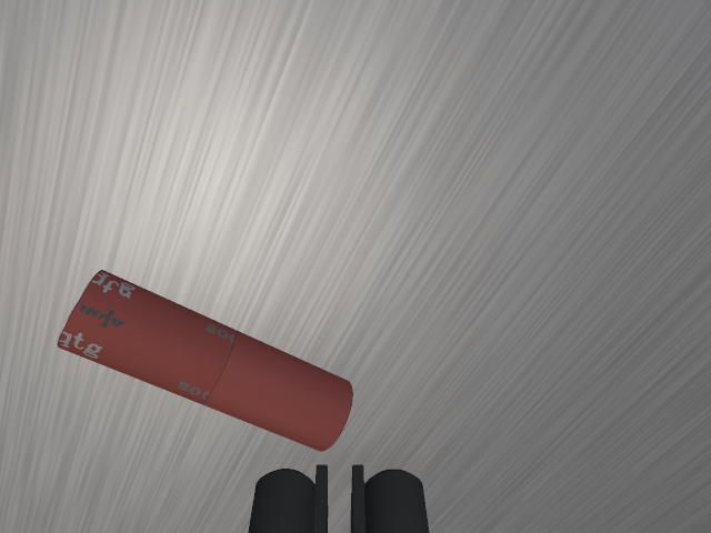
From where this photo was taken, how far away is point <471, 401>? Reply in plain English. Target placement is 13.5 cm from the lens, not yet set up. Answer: Looks like 11.1 cm.
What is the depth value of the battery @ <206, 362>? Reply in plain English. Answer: The depth is 8.7 cm.
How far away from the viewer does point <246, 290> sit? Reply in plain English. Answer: Somewhere near 9.5 cm.
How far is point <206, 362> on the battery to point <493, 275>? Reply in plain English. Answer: About 5.2 cm.
